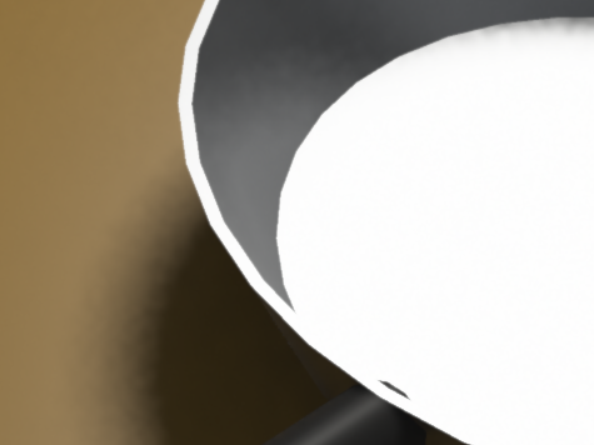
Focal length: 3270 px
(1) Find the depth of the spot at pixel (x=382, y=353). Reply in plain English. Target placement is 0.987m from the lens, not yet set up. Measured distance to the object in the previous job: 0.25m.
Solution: Close to 0.762m.
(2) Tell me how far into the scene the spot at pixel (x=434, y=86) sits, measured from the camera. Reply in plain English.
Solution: The spot at pixel (x=434, y=86) sits about 0.836m away.
